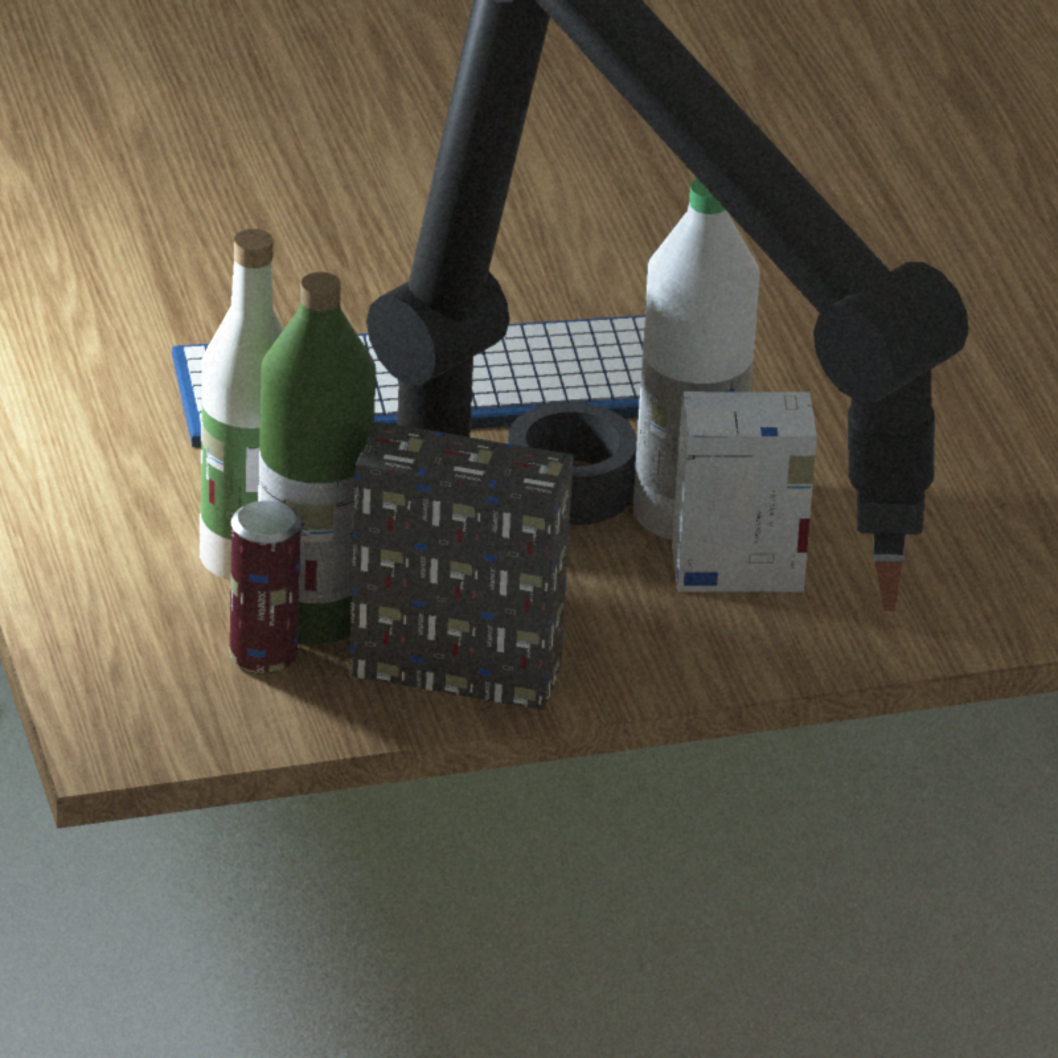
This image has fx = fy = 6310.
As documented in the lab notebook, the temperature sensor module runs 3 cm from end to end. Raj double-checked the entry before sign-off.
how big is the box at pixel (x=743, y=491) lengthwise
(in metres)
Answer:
0.16 m
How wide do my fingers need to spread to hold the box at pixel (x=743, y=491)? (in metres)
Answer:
0.11 m
